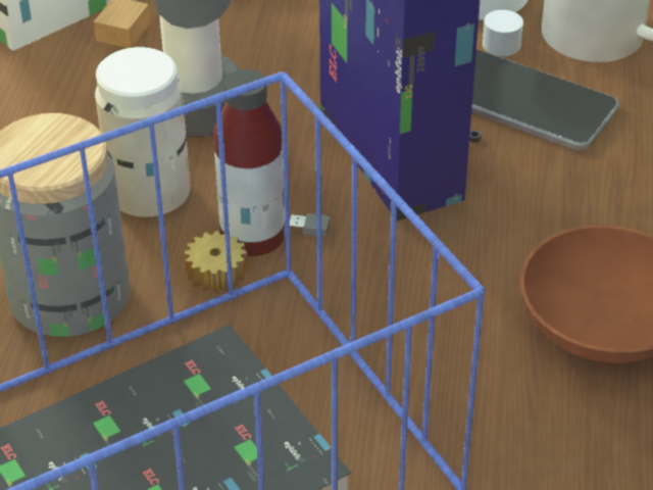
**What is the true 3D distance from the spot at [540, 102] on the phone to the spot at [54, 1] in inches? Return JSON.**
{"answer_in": 17}

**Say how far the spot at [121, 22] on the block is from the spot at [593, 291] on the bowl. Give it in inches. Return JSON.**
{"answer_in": 19.2}

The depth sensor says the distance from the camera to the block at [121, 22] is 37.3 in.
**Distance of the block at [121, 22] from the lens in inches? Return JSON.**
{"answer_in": 37.3}

